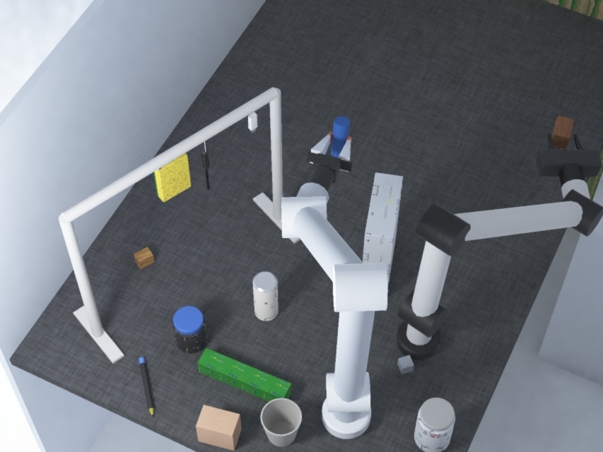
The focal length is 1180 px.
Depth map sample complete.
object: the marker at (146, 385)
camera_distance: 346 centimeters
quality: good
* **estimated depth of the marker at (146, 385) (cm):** 346
